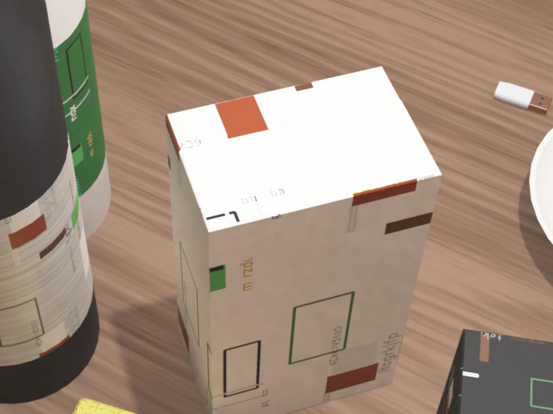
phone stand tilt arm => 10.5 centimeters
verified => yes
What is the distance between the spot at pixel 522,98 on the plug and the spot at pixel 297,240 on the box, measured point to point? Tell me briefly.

Looks like 31 centimeters.

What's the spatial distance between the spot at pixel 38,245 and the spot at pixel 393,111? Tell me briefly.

Around 16.7 centimeters, point to point.

